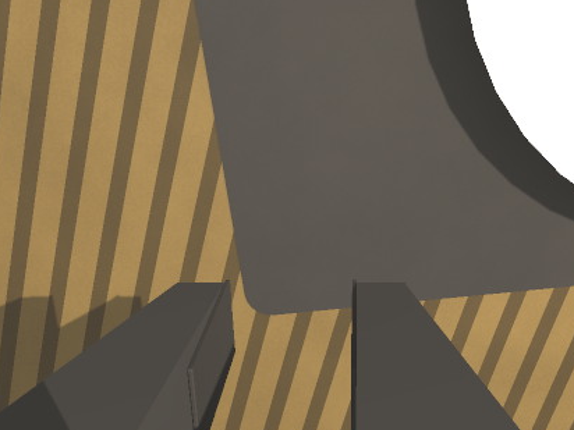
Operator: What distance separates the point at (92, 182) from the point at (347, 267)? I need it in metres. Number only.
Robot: 0.082
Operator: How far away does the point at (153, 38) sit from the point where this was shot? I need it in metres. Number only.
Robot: 0.186
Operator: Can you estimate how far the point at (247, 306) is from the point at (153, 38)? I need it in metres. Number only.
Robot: 0.087
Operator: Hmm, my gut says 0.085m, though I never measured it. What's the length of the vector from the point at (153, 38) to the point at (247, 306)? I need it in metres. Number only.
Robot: 0.087
